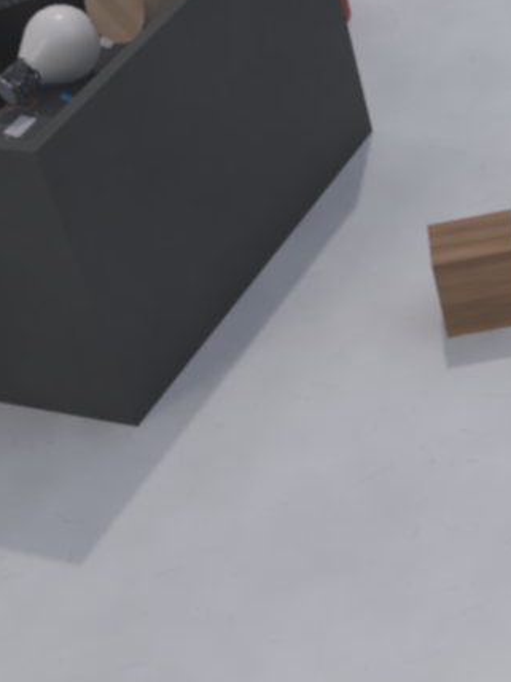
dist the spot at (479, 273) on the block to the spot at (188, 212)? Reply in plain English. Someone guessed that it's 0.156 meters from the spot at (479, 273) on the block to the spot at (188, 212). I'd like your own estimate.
That's roughly 0.113 meters.

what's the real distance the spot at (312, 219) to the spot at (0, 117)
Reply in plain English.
roughly 0.133 meters

